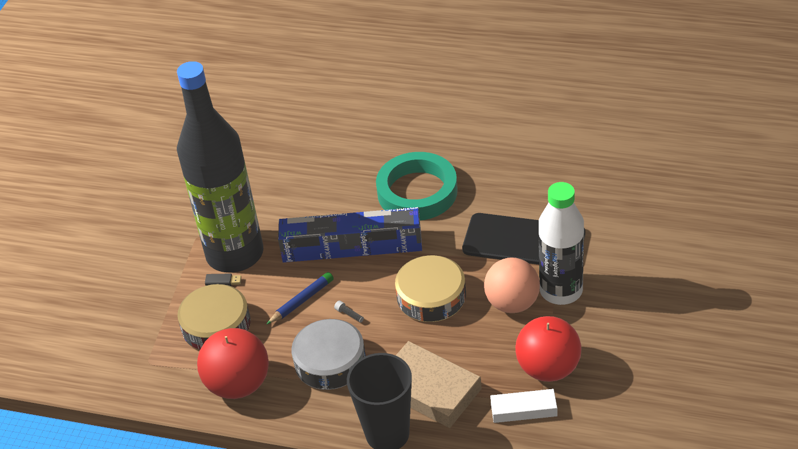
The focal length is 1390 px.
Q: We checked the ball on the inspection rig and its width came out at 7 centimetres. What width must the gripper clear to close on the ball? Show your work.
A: Real size = 7.0 cm (from the question)
So the width is 7.0 cm.
